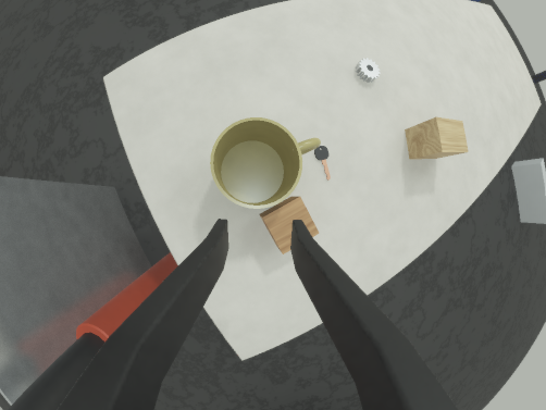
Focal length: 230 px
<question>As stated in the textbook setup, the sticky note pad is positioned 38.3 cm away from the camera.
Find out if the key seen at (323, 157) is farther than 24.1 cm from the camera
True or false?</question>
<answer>true</answer>
